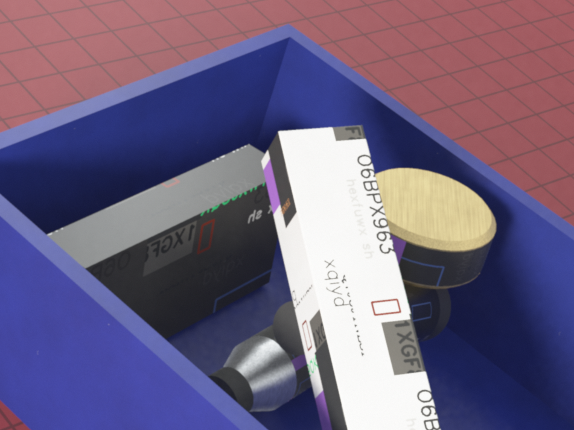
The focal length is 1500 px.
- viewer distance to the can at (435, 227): 88cm
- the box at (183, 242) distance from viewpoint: 87.9cm
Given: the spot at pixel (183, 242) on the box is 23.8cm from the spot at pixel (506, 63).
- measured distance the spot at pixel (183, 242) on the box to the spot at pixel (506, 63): 23.8cm
